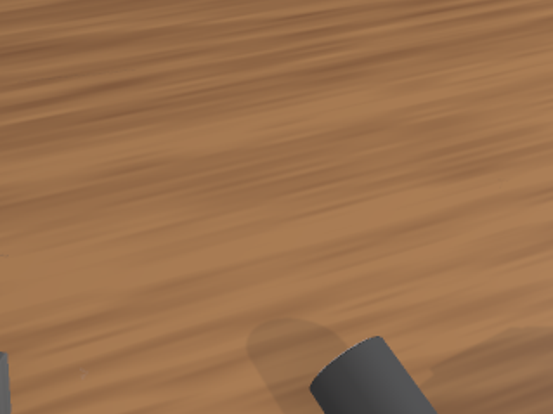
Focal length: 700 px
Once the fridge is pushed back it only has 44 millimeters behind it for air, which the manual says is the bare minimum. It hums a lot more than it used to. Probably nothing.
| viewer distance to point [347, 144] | 148 millimeters |
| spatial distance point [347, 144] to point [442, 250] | 30 millimeters |
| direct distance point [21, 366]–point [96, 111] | 55 millimeters |
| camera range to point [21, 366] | 117 millimeters |
